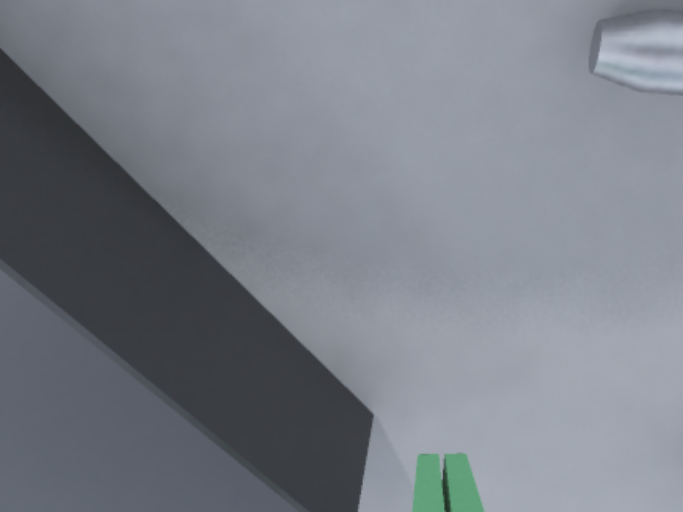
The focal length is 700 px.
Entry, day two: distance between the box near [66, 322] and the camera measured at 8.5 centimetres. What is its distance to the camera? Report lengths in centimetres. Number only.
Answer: 8.5
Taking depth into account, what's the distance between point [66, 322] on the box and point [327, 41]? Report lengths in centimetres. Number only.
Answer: 4.6
